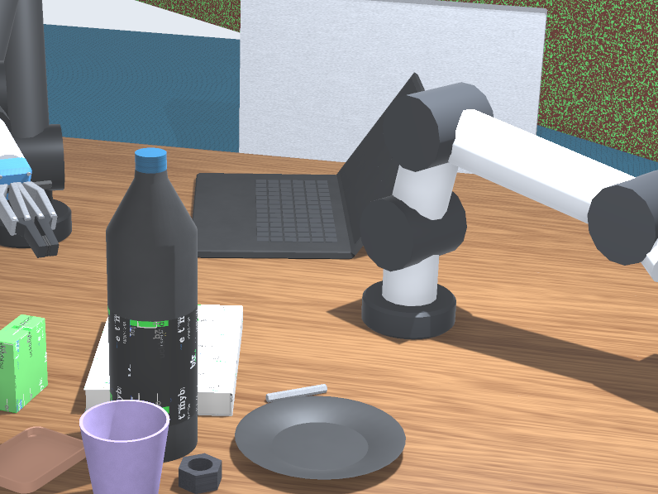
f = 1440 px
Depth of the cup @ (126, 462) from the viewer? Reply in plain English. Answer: Approximately 1.31 m.
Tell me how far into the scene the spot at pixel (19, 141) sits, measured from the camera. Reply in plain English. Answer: The spot at pixel (19, 141) sits about 1.93 m away.
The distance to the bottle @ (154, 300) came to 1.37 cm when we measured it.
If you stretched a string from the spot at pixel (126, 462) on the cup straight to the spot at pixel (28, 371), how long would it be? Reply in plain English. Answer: They're about 0.27 m apart.
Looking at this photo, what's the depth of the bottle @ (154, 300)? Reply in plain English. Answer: Roughly 1.37 m. The 1.37 cm figure must have the wrong number or unit.
